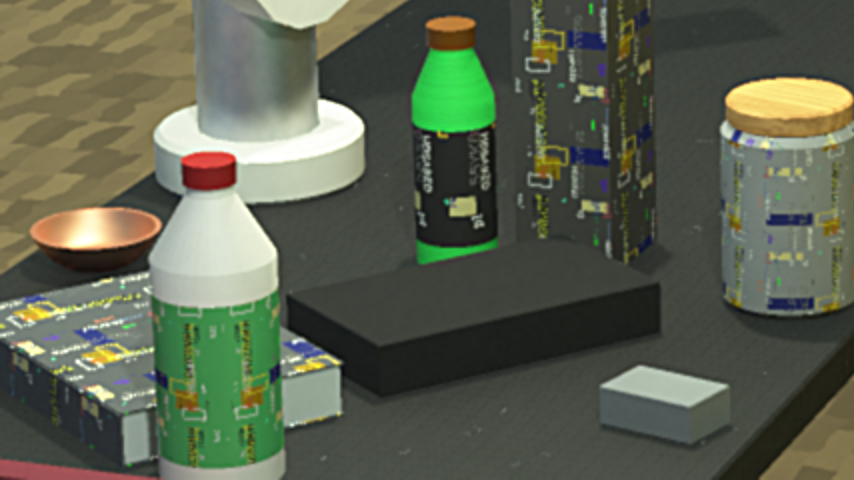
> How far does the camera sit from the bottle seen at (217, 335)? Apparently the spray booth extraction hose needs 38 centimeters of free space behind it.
258 centimeters.
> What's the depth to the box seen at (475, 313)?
278 centimeters.
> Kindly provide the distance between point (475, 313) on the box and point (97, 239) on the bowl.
33 centimeters.
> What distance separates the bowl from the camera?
300 centimeters.
